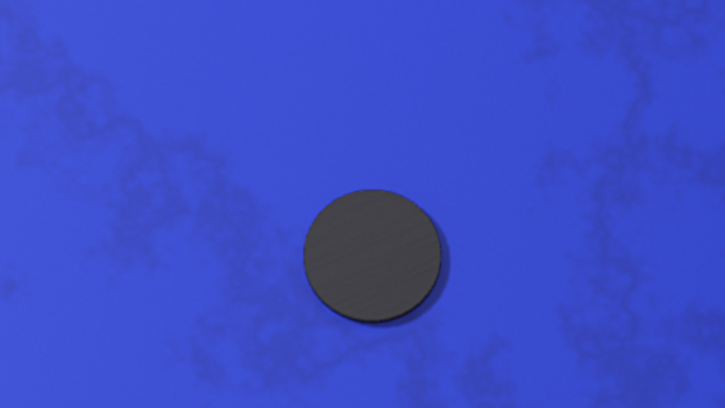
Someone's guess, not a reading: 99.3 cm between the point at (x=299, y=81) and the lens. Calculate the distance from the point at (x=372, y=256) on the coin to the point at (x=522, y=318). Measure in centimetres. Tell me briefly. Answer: Around 3 cm, point to point.
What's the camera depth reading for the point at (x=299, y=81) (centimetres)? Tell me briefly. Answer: 104.5 cm.
